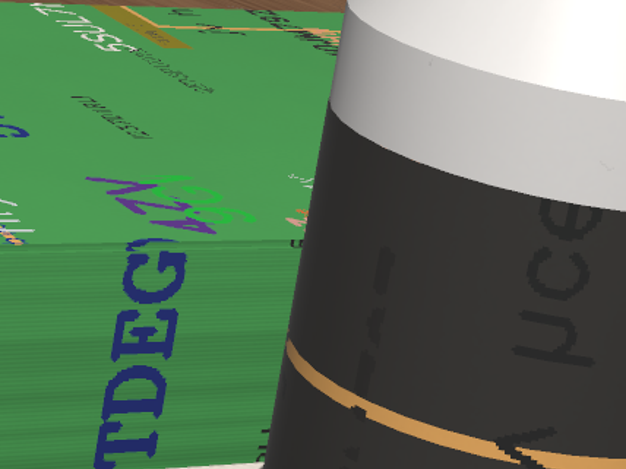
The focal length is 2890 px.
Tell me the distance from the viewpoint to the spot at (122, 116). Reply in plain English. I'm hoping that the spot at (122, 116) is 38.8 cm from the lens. Looks like 47.9 cm.
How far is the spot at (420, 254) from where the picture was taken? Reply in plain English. The camera is 33 cm from the spot at (420, 254).
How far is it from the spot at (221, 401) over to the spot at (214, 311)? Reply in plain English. Around 1.5 cm.
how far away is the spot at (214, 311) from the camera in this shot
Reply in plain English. Close to 42.4 cm.
